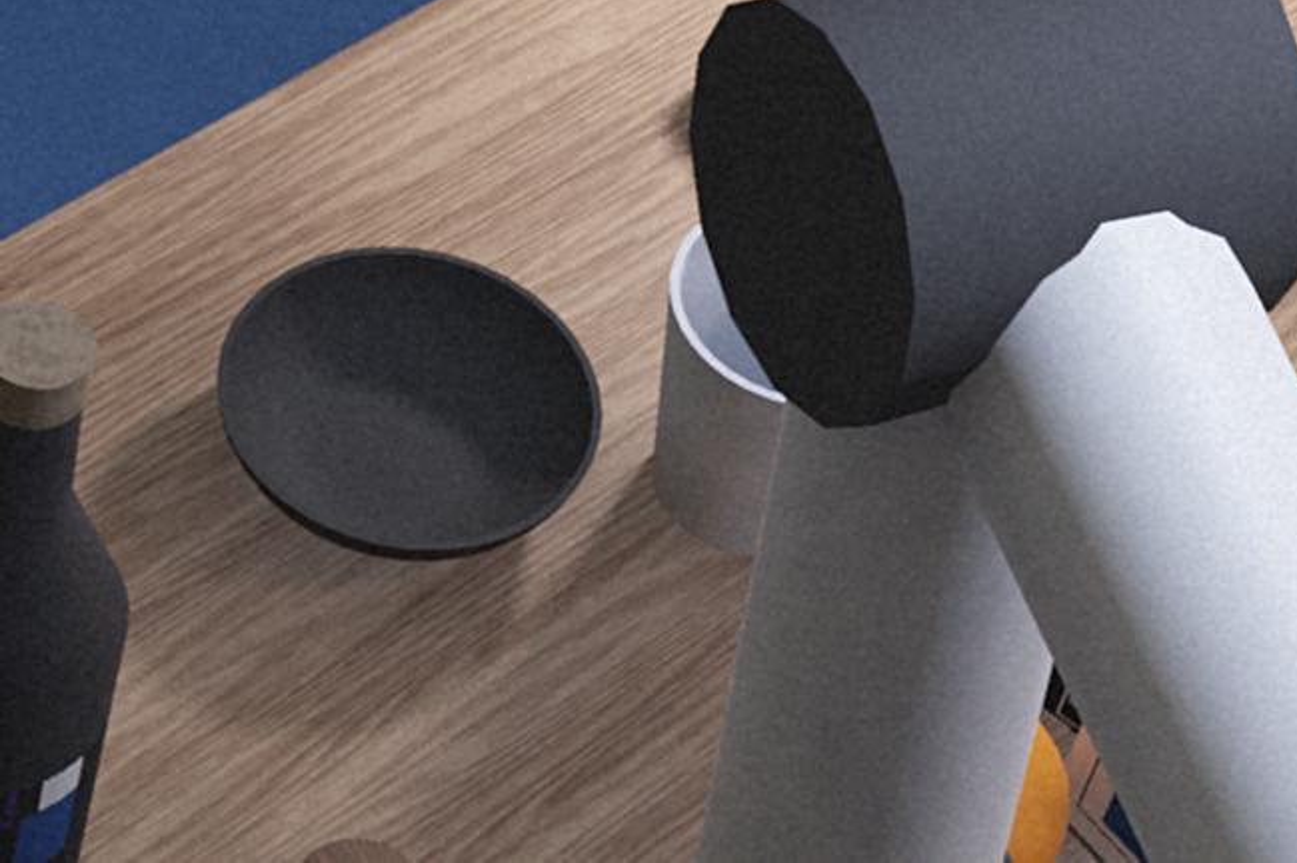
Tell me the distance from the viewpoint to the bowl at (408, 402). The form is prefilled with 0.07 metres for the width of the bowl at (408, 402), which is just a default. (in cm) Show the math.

Actual size ≈ 12.7 cm
Endpoints: (218, 403), (600, 403)
Size in pixels = 600 − 218 = 382 px
Focal length ≈ 5130 px
Distance from the camera = focal length × actual size ÷ size in pixels = 5130 × 12.7 ÷ 382 = 170.6 cm
